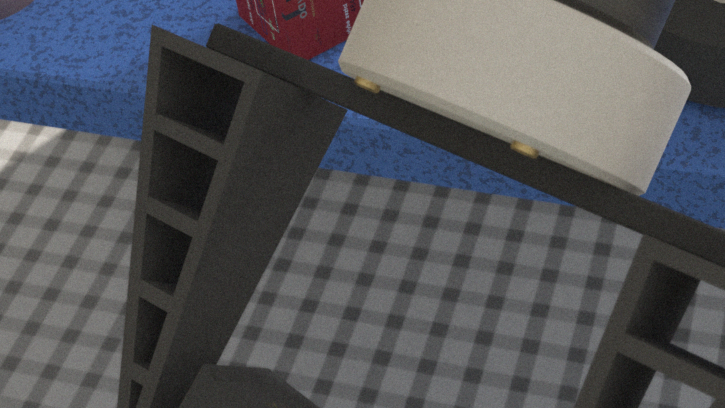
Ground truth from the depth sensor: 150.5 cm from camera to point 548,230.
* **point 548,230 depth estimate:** 150.5 cm
